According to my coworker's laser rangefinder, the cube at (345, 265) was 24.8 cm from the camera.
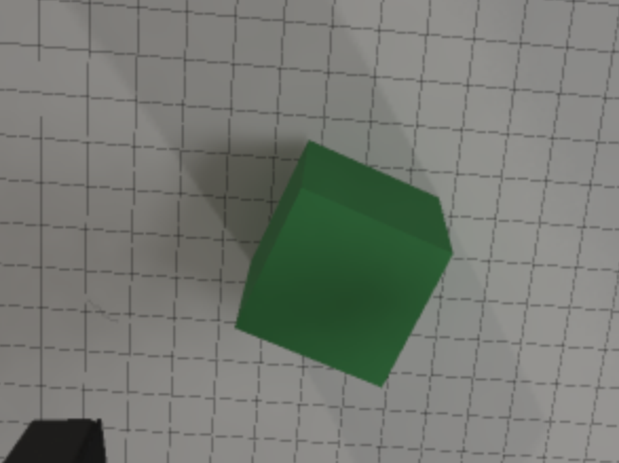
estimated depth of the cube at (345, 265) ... 24.8 cm
